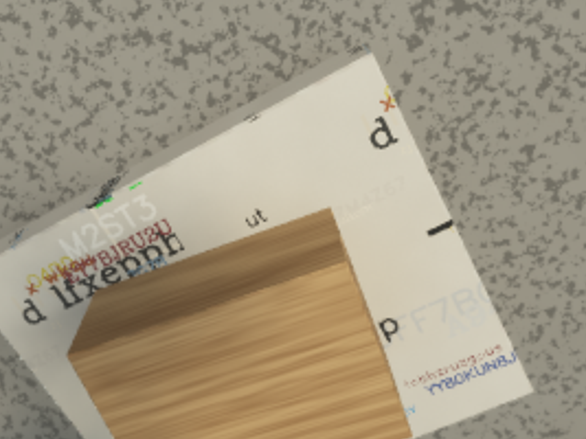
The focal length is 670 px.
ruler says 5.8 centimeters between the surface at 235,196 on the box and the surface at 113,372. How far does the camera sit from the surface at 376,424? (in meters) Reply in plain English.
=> The distance between the lens and the surface at 376,424 is 0.176 m.
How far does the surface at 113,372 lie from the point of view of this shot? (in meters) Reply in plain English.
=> Along the camera's viewing axis, the surface at 113,372 is 0.166 m out.
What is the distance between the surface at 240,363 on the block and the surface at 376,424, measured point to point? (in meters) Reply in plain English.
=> Taking depth into account, the surface at 240,363 on the block and the surface at 376,424 are 0.039 m apart.
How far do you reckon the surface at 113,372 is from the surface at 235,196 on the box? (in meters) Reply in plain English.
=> From the surface at 235,196 on the box to the surface at 113,372 it is 0.058 m.
